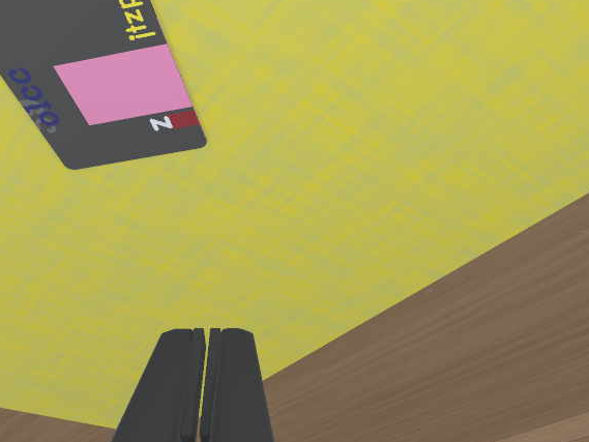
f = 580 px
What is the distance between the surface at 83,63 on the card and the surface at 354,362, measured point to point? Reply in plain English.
Around 258 mm, point to point.
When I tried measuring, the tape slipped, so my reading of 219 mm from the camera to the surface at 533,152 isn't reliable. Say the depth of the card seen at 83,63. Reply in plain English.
The card seen at 83,63 sits about 177 mm away.
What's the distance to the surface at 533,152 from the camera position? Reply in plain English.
Close to 222 mm.
